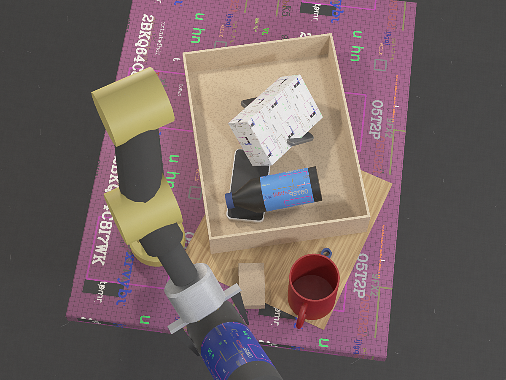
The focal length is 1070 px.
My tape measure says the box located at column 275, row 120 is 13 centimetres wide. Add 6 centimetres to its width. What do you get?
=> 19 centimetres
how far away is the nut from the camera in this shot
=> Approx. 258 centimetres
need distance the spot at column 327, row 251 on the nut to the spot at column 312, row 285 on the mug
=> Approx. 9 centimetres
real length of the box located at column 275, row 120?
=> Approx. 22 centimetres
